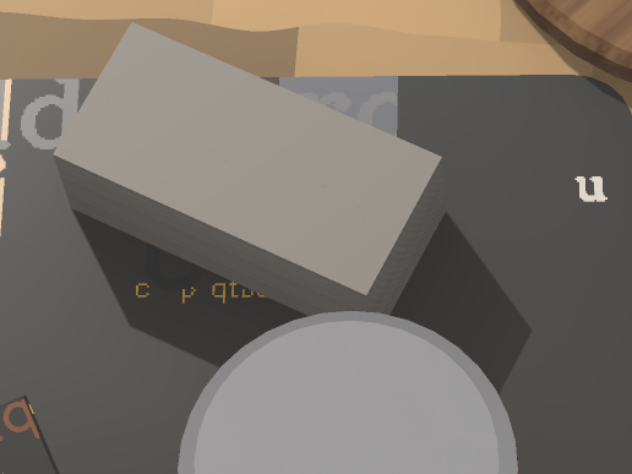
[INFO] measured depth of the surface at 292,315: 802 mm
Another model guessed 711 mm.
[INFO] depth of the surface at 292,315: 802 mm
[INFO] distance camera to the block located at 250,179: 782 mm
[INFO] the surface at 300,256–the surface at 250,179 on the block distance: 25 mm
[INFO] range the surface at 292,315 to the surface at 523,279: 61 mm
